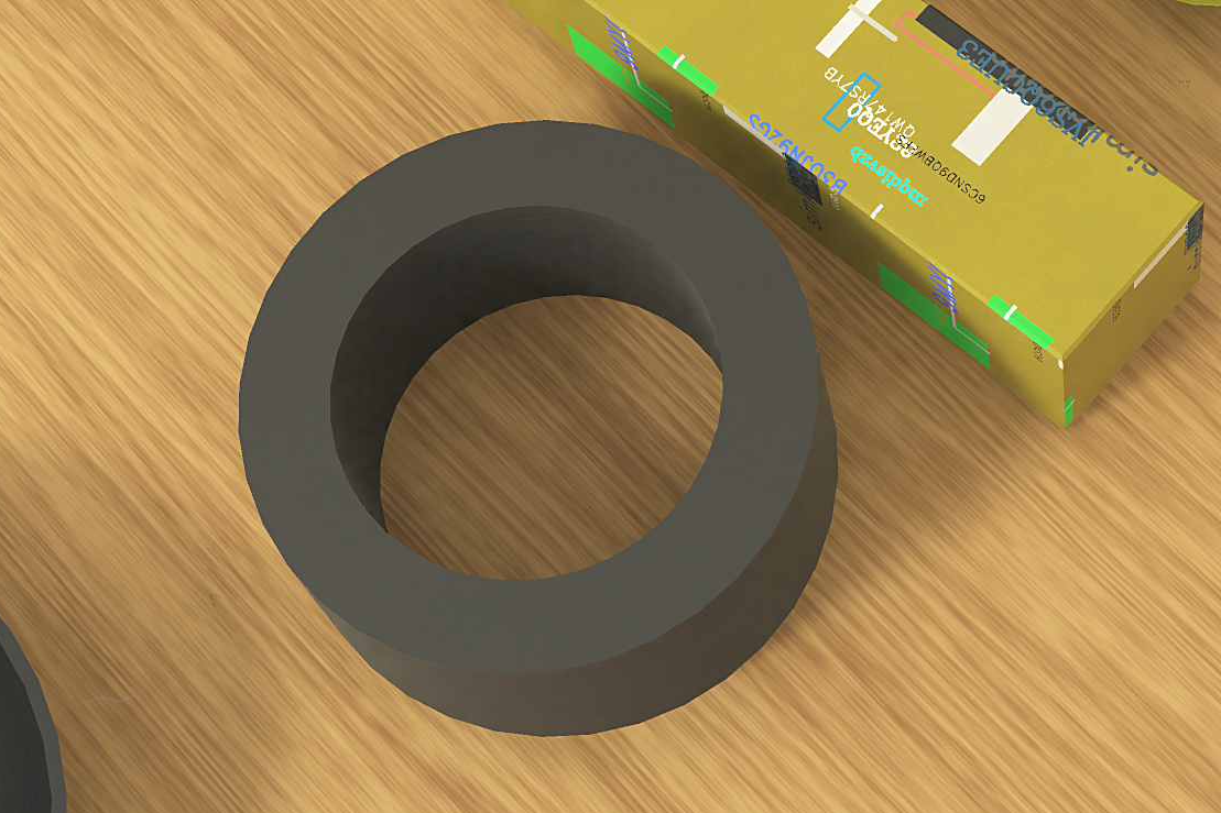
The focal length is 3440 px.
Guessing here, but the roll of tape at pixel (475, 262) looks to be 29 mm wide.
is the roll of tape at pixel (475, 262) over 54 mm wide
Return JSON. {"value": true}
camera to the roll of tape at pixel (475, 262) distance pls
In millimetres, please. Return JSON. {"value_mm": 689}
